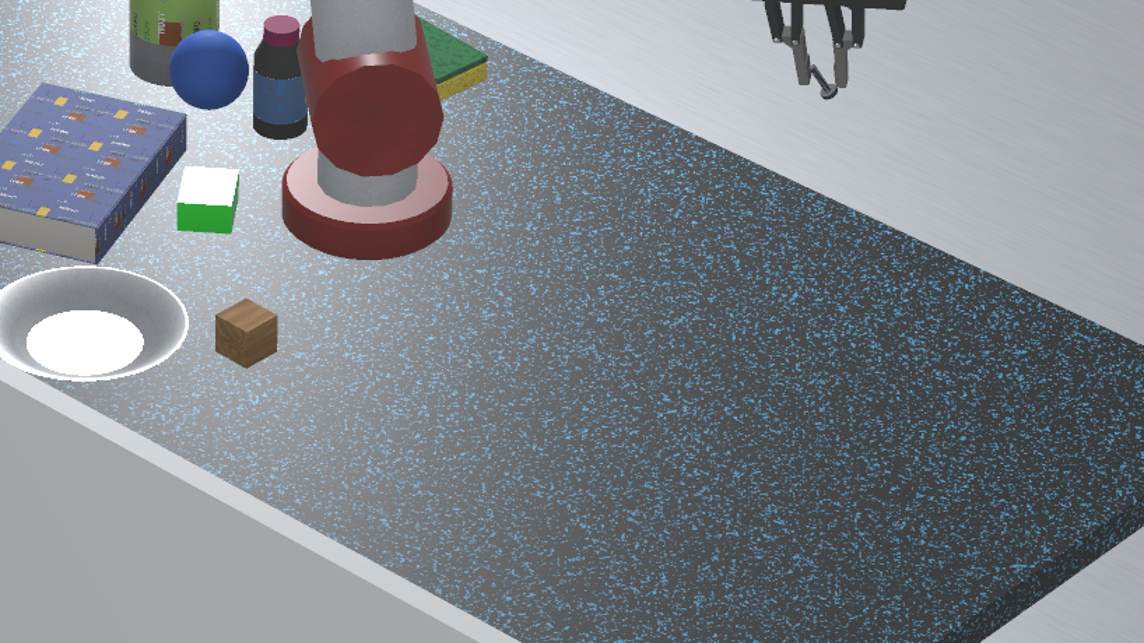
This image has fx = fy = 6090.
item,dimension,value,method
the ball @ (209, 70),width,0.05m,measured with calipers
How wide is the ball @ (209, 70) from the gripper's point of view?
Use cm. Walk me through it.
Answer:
True size = 5.0 cm (as stated)
No estimate is needed, so the answer is 5.0 cm.
